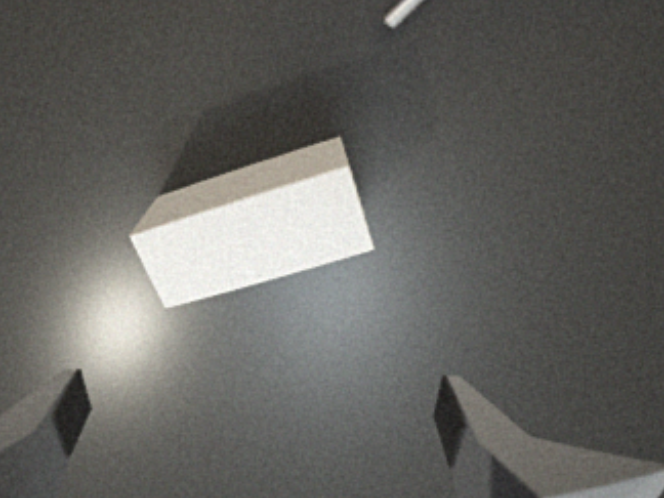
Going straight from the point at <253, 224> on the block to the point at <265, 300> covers 6.5 cm.
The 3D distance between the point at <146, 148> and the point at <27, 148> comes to 5.4 cm.
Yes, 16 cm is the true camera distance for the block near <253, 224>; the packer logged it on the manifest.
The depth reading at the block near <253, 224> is 16 cm.
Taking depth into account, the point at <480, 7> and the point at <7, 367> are 28.3 cm apart.
